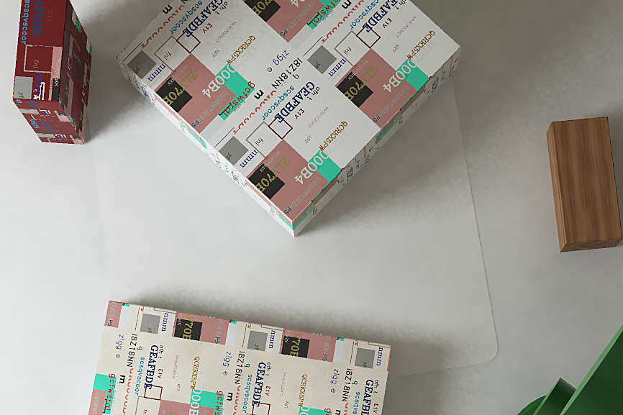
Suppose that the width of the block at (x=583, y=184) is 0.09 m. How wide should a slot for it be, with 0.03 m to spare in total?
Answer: That would be 0.12 m.
